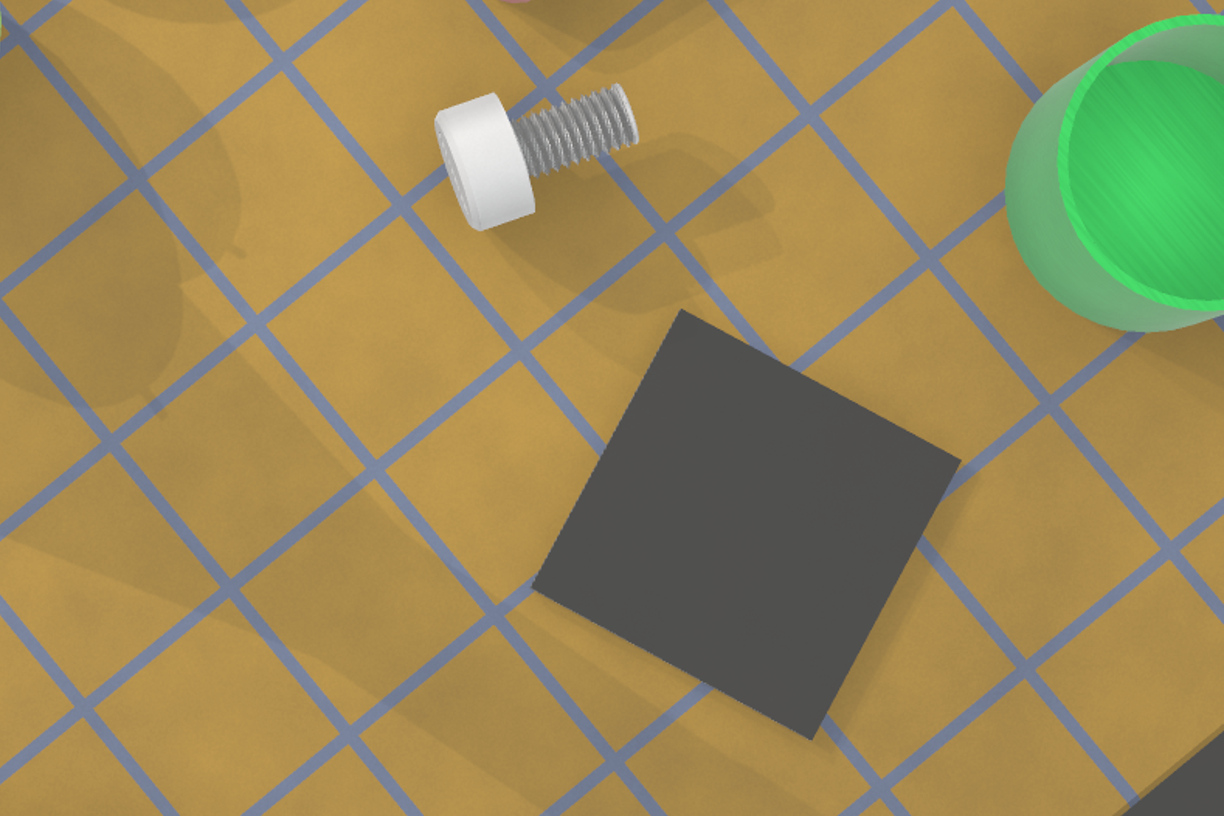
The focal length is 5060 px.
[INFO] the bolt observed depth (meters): 1.5
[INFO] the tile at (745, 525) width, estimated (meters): 0.1
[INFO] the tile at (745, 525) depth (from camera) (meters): 1.52
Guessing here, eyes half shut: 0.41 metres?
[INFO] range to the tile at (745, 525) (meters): 1.52
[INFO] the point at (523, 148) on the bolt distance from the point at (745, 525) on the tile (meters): 0.13
